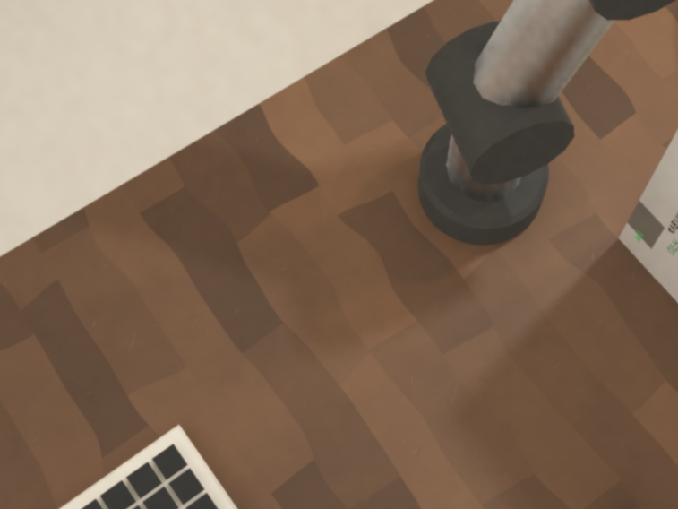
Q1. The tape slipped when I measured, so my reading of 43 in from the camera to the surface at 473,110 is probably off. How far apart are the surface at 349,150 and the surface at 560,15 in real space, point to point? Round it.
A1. 10 in

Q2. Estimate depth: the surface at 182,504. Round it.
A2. 26 in

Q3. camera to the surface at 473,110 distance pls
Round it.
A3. 24 in

